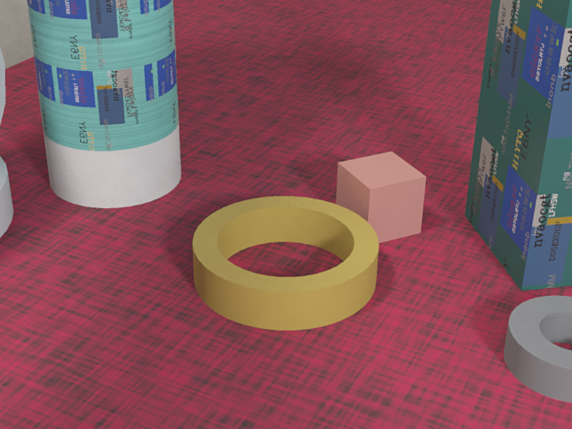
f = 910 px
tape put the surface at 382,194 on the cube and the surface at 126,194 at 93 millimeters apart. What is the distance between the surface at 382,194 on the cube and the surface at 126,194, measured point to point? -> Measured point to point, the surface at 382,194 on the cube and the surface at 126,194 are 93 millimeters apart.
